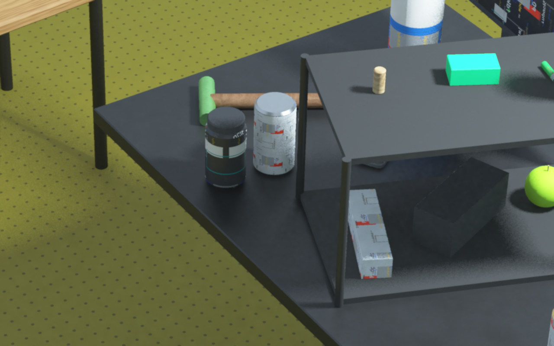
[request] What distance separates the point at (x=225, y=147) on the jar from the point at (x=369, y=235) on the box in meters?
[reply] 0.28 m.
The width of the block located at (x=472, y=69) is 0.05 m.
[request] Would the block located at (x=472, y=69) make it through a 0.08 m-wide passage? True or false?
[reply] True.
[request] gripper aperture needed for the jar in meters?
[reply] 0.07 m.
